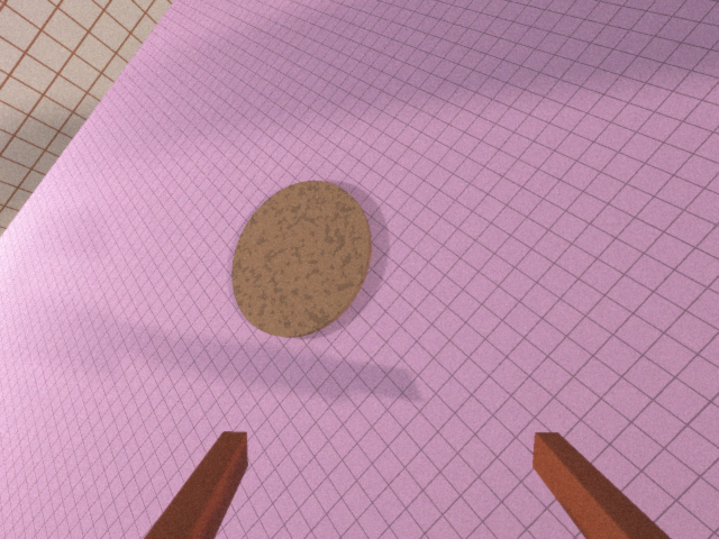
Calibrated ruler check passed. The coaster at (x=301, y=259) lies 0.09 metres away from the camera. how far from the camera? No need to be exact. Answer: Depth: 0.09 metres.
